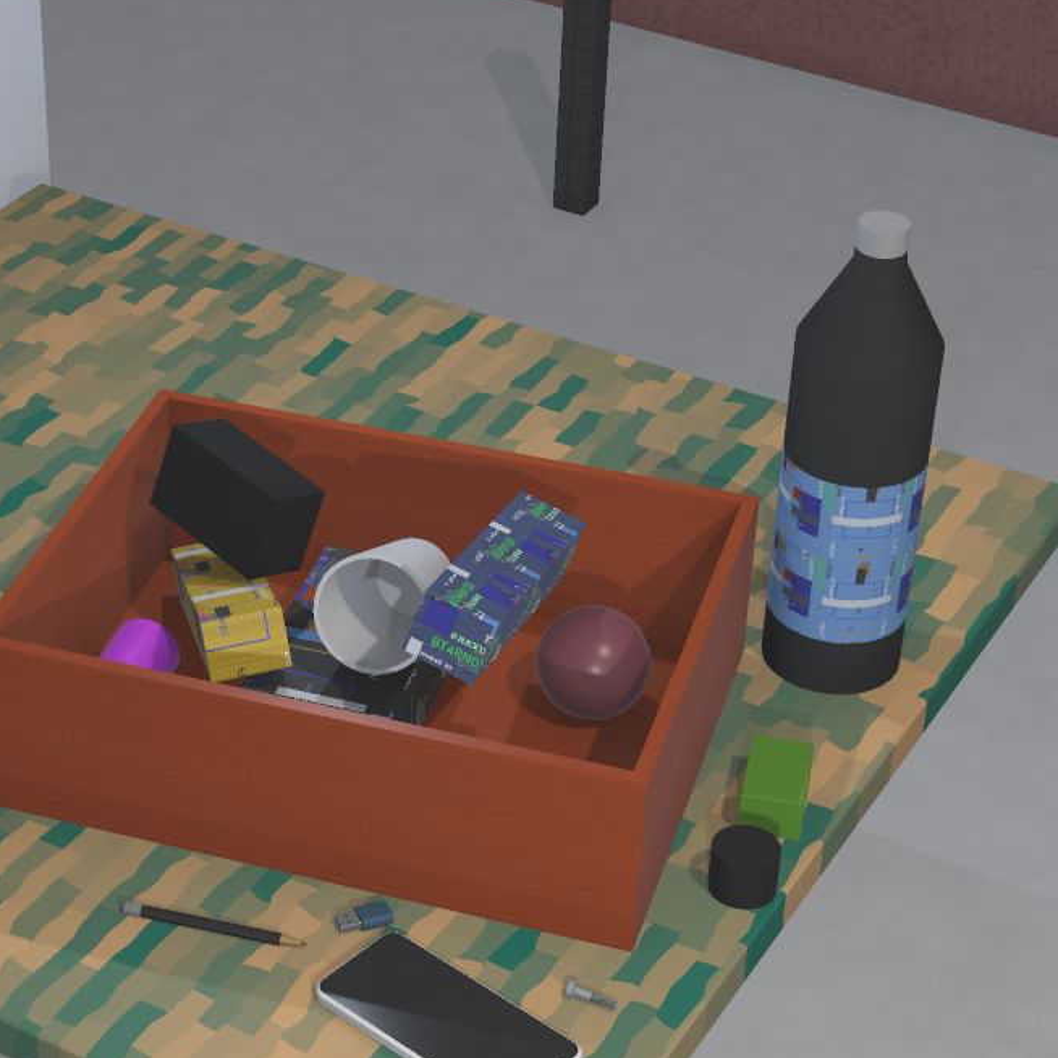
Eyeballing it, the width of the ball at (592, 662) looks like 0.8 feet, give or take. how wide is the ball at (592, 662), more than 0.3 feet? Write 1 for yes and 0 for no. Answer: 0
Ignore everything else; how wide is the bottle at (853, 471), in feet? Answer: 0.3
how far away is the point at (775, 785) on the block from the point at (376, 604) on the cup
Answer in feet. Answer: 0.9
